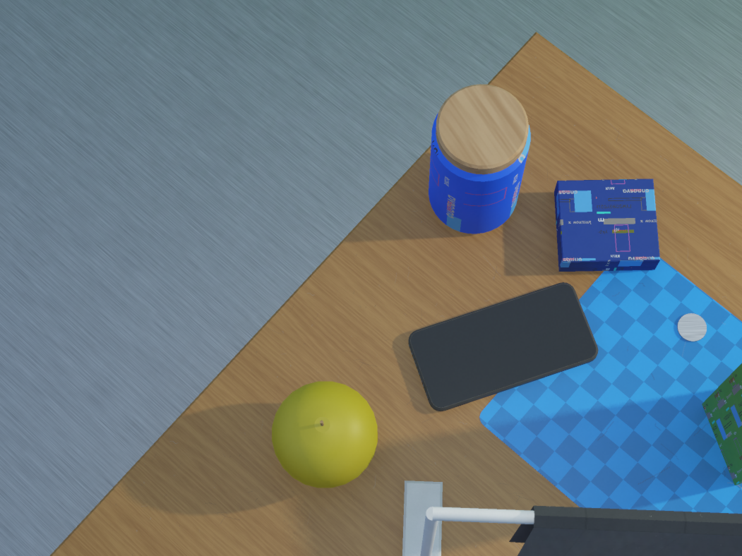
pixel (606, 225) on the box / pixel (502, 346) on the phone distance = 13.2 cm
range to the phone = 113.4 cm
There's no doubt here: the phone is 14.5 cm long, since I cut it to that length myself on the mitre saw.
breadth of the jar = 7.2 cm
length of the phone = 14.5 cm
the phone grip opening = 6.9 cm
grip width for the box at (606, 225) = 8.2 cm
